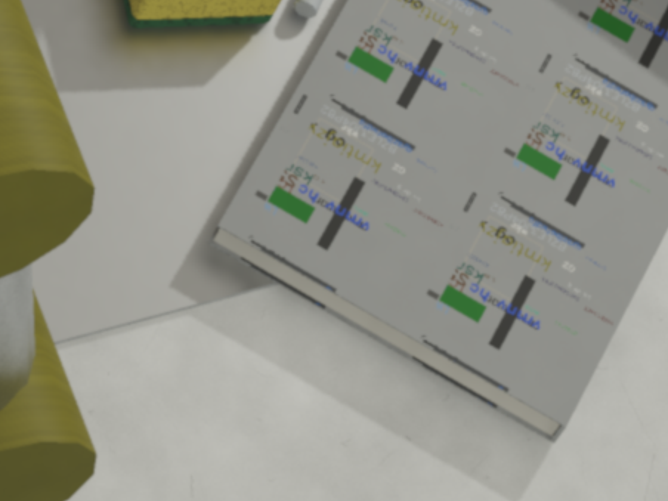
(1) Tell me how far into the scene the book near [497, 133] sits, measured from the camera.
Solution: The book near [497, 133] sits about 7.5 ft away.
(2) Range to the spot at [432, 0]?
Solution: It's 7.6 ft away.
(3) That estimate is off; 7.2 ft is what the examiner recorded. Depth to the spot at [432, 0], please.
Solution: No need to estimate: it's 7.2 ft.
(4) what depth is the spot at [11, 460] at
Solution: 6 ft.
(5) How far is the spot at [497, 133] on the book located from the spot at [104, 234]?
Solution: I get 0.6 ft.
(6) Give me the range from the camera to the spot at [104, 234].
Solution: The depth is 6.9 ft.
